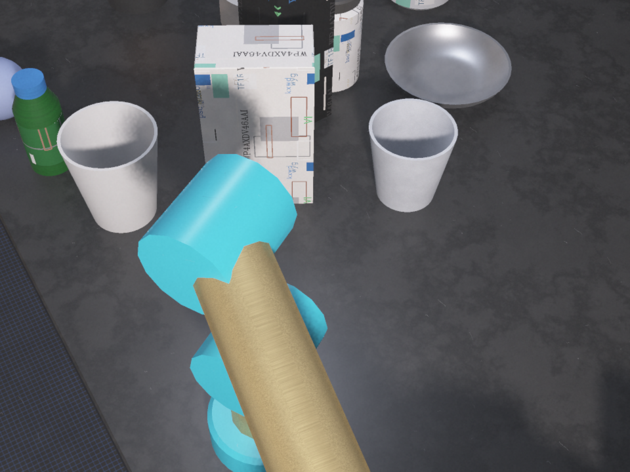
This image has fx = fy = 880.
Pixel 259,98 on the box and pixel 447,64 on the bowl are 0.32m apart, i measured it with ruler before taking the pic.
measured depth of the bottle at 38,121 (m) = 0.83
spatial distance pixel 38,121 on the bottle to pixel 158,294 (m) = 0.2
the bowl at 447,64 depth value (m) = 1
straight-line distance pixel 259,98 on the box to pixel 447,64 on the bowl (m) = 0.32
